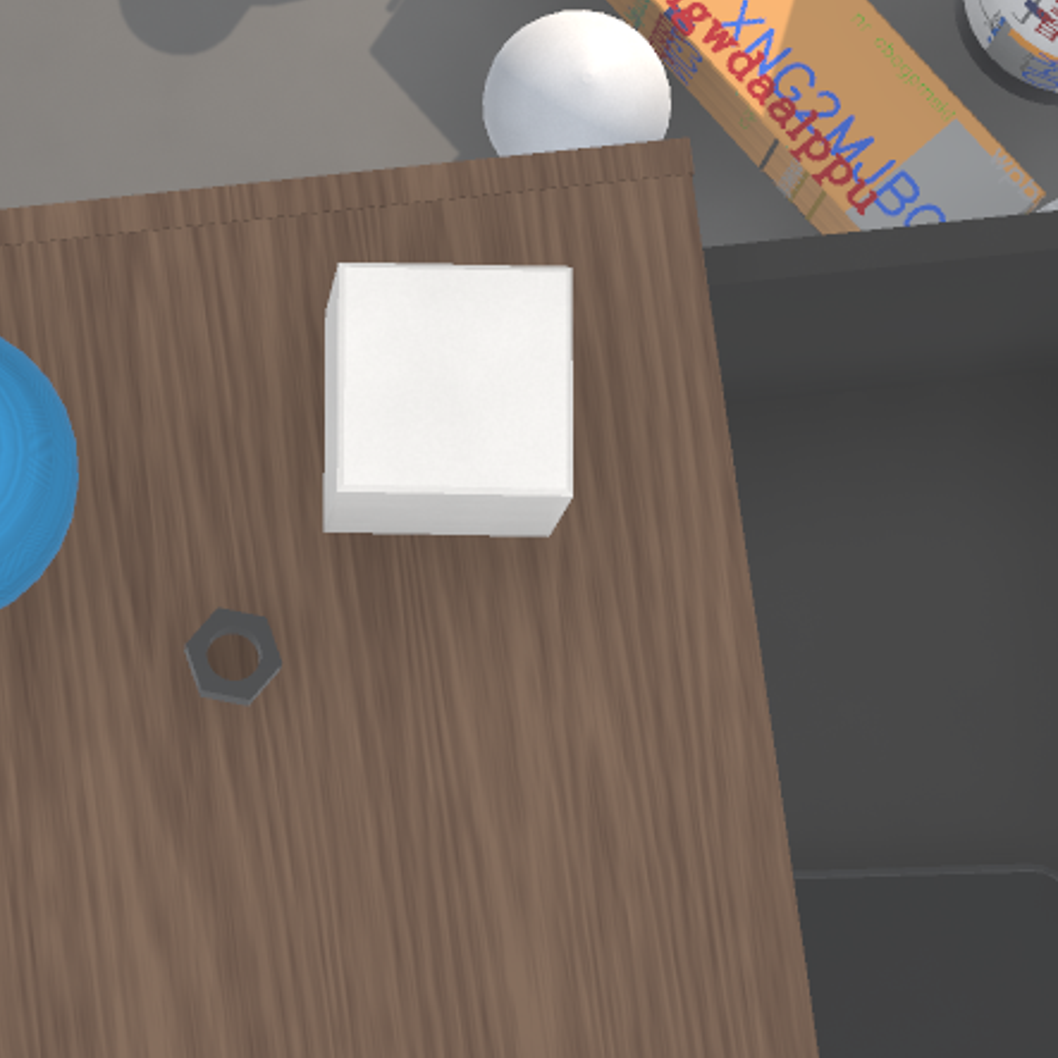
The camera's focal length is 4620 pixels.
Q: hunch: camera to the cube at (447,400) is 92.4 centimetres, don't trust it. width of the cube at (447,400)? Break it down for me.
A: Distance ≈ 84.2 cm
Endpoints: (325, 400), (571, 400)
Span in pixels = 571 - 325 = 246 px
Physical span = distance × span in pixels / focal length = 84.2 × 246 / 4620 = 4.5 cm
